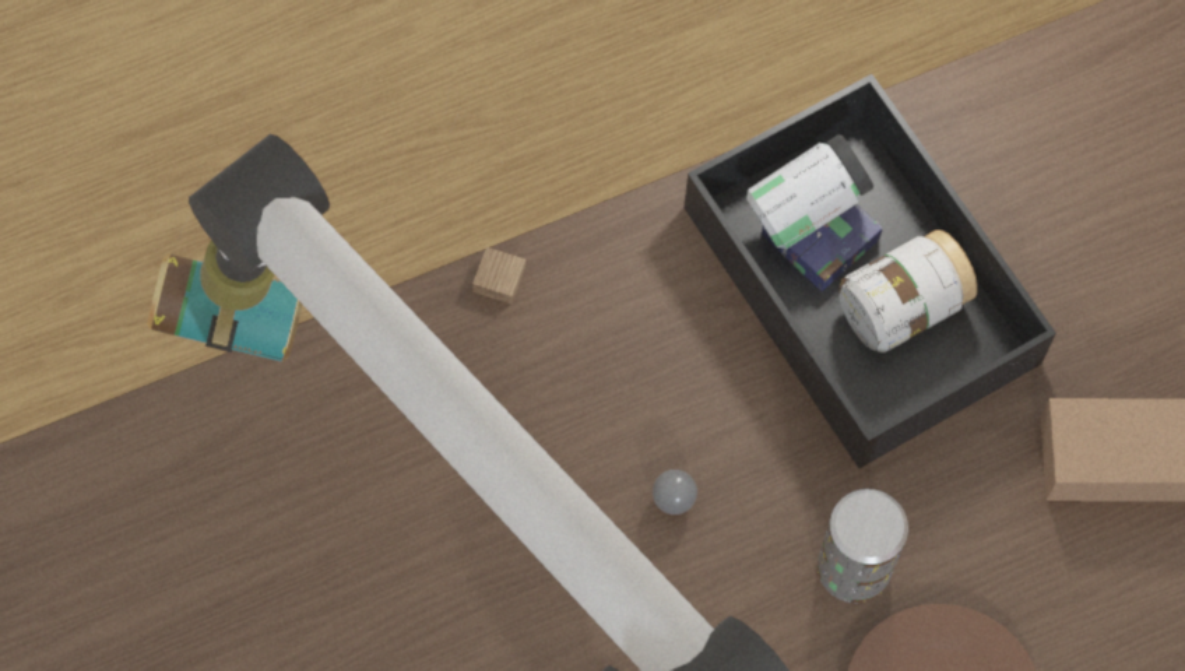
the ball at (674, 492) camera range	2.44 metres.
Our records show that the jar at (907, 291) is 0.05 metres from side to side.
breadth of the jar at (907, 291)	0.05 metres.
